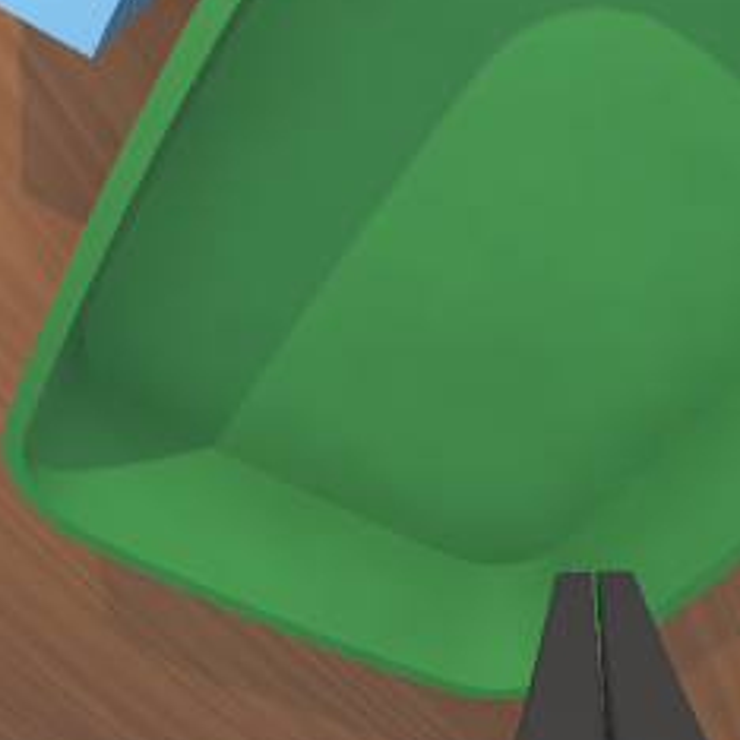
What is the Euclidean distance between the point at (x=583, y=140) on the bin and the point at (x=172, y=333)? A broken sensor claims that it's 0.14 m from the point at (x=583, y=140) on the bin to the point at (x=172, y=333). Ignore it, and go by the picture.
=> 0.154 m
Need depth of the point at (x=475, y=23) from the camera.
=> 0.239 m
